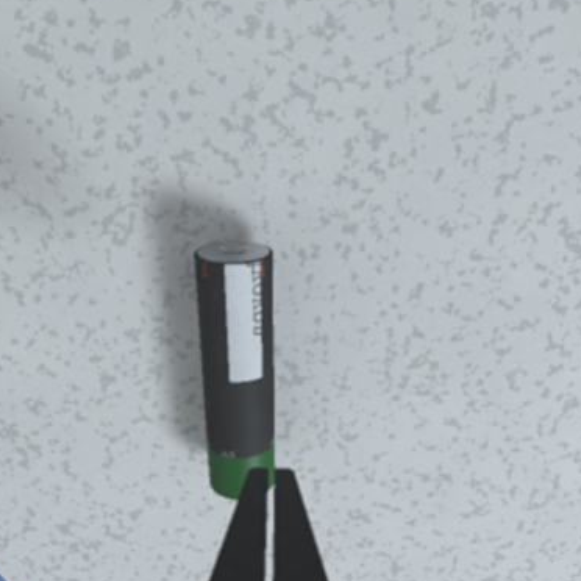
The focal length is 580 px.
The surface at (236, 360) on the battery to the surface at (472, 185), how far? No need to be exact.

7 cm

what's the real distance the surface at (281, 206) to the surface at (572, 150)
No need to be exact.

7 cm

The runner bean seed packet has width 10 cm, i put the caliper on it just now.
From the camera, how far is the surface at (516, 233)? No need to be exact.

15 cm

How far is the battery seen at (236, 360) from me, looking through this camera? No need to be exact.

13 cm

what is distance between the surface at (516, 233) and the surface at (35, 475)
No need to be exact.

15 cm

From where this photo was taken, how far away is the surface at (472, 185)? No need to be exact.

14 cm

